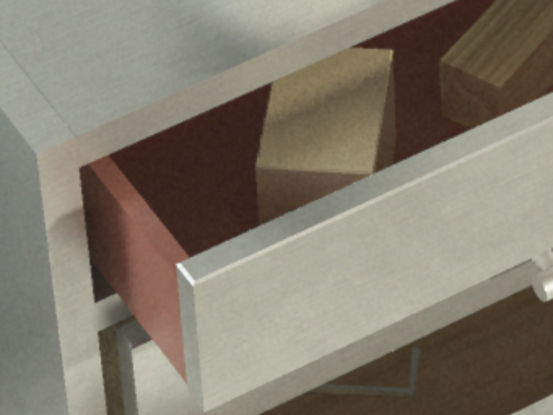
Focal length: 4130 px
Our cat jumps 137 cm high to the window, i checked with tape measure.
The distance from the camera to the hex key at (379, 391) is 169 cm.
